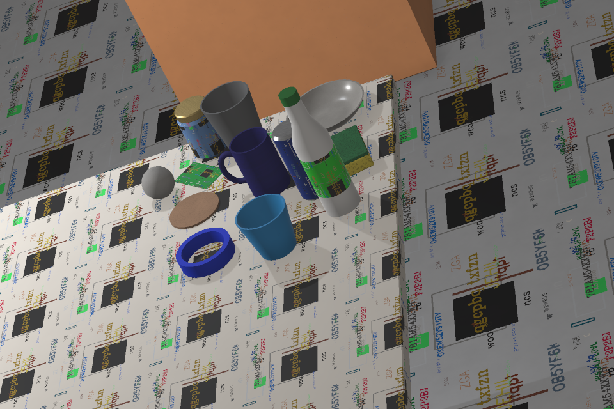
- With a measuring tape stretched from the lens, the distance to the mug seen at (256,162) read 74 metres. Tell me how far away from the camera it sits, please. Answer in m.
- I think there's been a mix-up: it looks like 3.44 metres, not 74 metres.
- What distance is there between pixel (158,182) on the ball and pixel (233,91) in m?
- It's about 0.2 metres.
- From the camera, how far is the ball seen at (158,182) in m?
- Depth: 3.58 metres.
